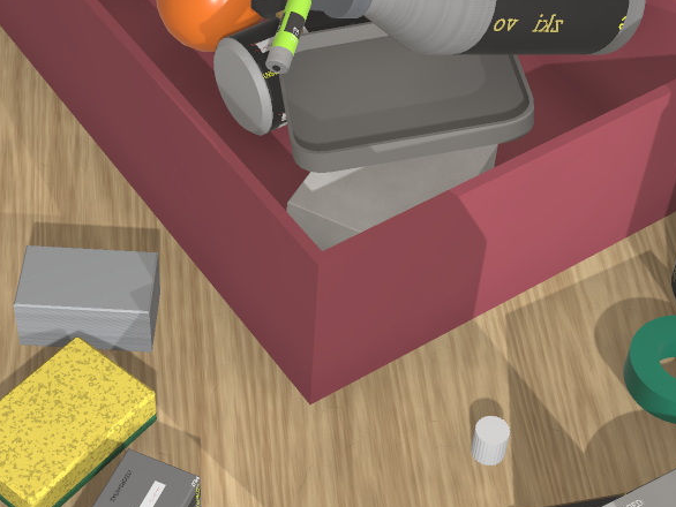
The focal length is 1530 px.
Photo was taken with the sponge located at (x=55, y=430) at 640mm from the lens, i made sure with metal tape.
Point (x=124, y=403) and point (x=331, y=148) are 150mm apart.
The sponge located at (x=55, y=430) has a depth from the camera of 640mm.
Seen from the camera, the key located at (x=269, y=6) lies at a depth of 773mm.
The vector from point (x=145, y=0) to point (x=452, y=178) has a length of 225mm.
